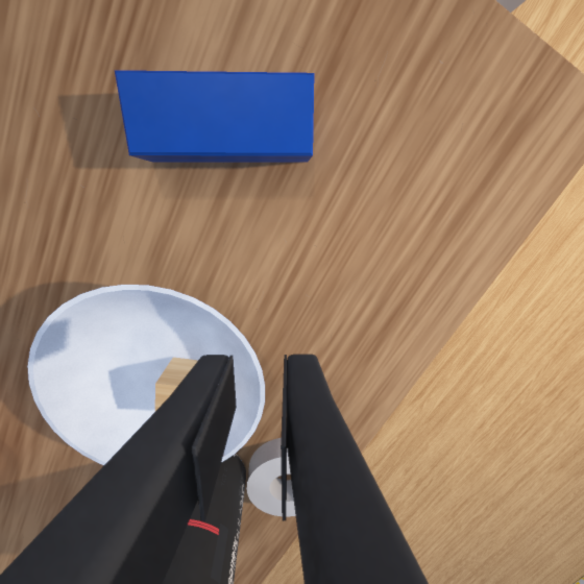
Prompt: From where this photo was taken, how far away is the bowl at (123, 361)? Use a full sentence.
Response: The camera sees the bowl at (123, 361) at a depth of 204 millimeters.

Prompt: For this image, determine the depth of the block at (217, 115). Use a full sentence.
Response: The depth at the block at (217, 115) is 135 millimeters.

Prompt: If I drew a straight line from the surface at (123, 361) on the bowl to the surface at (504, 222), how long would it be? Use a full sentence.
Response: The direct distance between the surface at (123, 361) on the bowl and the surface at (504, 222) works out to 285 millimeters.

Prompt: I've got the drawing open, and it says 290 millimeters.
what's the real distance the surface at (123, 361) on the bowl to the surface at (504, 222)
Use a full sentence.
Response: Going straight from the surface at (123, 361) on the bowl to the surface at (504, 222) covers 290 millimeters.

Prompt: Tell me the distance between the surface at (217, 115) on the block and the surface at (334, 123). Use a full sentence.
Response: Going straight from the surface at (217, 115) on the block to the surface at (334, 123) covers 70 millimeters.

